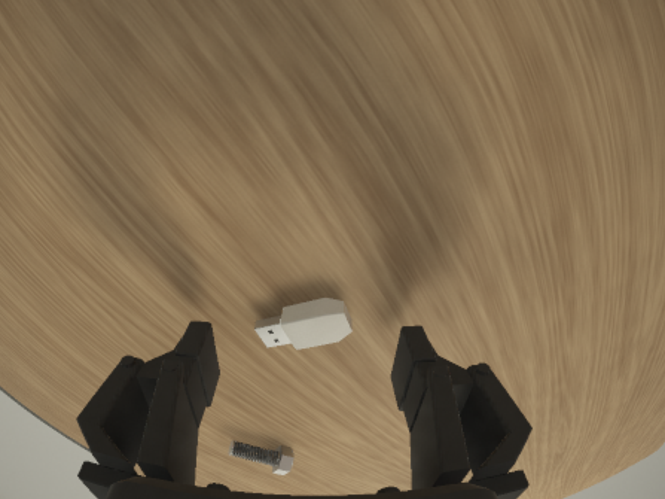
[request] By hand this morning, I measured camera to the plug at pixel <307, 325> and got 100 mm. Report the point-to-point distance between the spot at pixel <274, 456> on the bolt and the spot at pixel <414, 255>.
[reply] 147 mm
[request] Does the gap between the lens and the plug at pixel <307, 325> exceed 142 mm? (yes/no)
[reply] no
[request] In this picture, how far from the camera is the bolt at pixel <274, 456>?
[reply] 167 mm
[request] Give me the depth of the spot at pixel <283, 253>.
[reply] 95 mm
